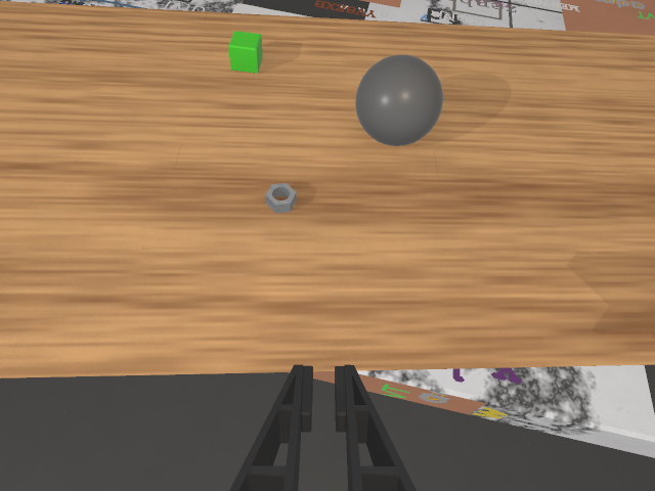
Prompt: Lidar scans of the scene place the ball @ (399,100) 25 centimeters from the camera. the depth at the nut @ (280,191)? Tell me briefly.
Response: It's 25.9 centimeters away.

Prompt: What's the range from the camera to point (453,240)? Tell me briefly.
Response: Depth: 25.4 centimeters.

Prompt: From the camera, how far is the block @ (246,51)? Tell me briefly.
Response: The depth is 31 centimeters.

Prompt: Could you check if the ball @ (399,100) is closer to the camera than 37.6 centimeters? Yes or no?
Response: yes

